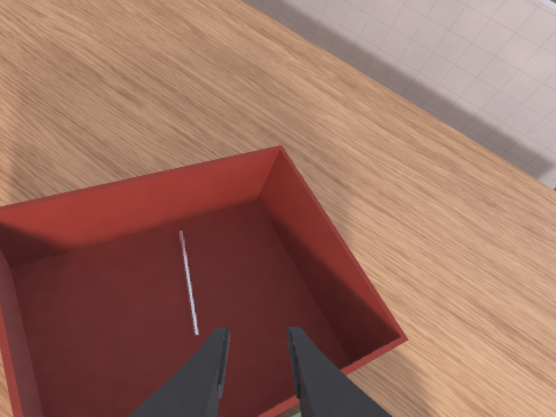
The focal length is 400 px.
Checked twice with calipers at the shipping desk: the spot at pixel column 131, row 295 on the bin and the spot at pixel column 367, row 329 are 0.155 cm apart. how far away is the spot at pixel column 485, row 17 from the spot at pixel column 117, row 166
0.488 m.
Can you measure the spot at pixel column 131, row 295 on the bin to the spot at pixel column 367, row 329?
Roughly 0.155 m. The 0.155 cm figure must have the wrong number or unit.
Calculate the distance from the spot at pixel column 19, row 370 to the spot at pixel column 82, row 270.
0.09 m.
